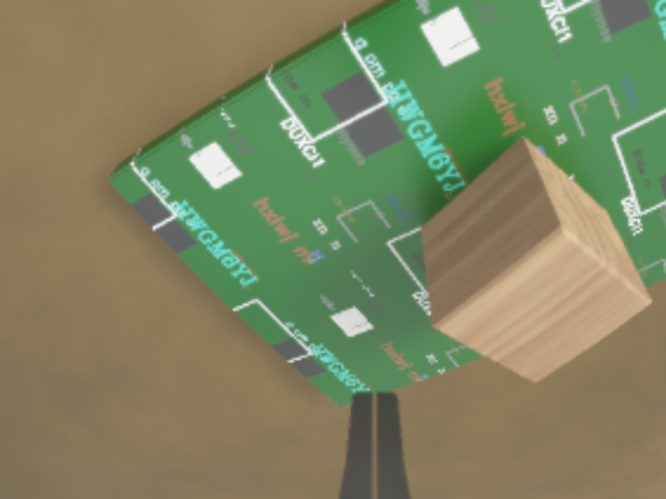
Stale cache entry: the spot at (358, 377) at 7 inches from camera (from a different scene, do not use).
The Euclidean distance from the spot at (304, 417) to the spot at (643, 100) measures 8 inches.
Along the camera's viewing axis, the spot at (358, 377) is 9 inches out.
